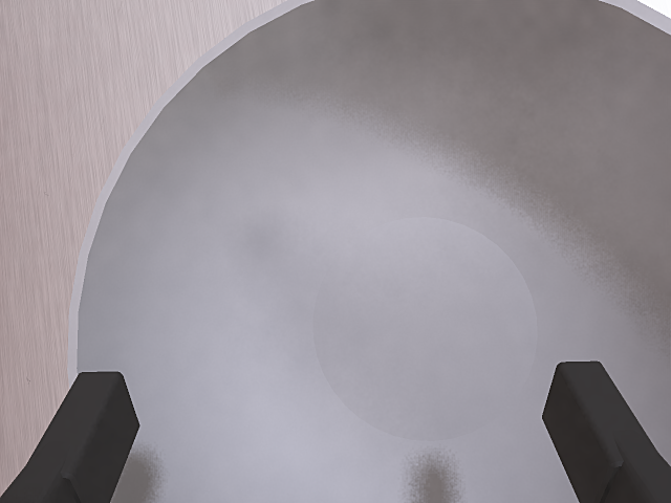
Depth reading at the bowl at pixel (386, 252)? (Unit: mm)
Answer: ~169 mm
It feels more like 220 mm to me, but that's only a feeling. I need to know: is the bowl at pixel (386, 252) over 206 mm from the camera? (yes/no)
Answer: No
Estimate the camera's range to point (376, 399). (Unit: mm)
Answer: ~165 mm
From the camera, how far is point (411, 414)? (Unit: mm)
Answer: ~162 mm
